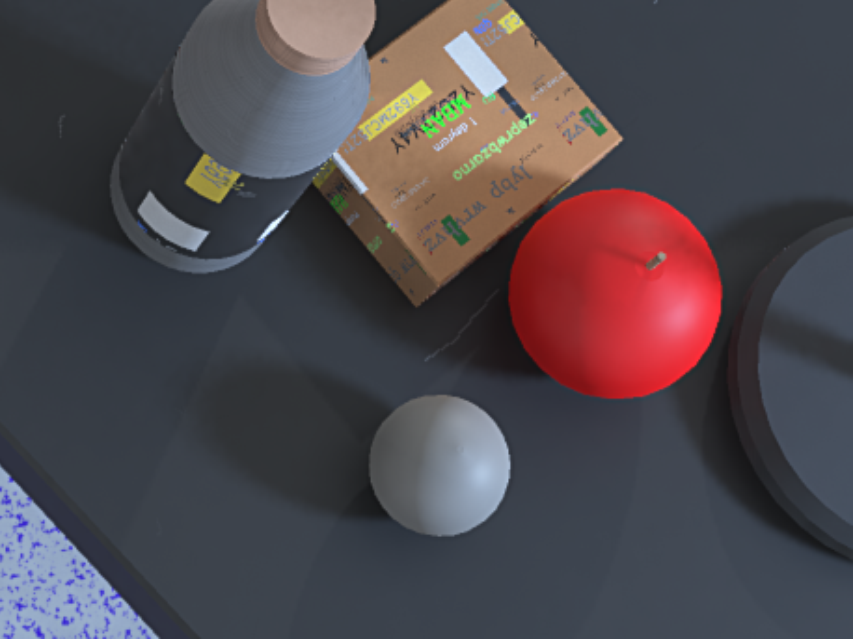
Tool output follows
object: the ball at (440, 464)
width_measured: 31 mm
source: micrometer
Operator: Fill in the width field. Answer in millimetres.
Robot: 31
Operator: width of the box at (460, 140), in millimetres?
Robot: 65
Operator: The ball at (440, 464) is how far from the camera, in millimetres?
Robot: 620
